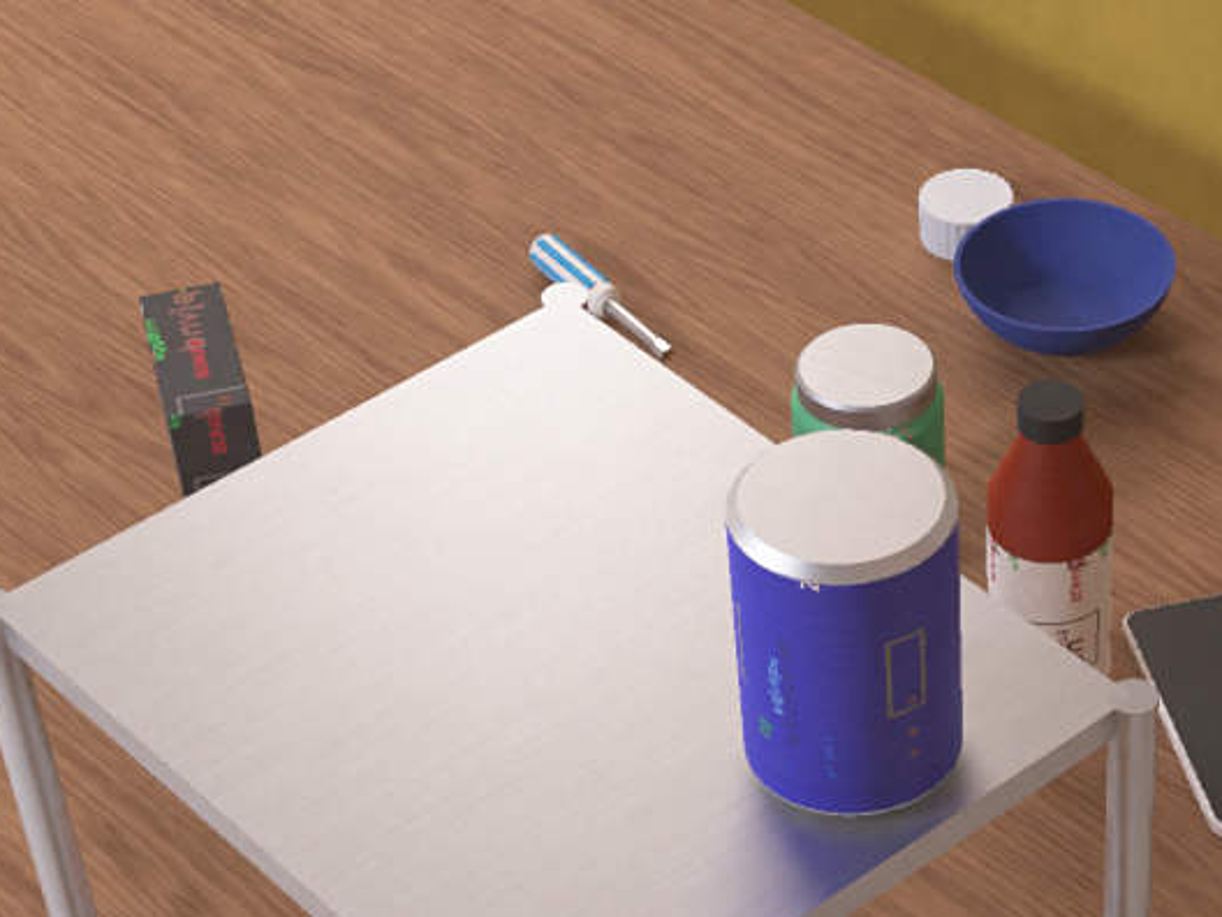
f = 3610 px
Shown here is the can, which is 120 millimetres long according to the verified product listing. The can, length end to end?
120 millimetres
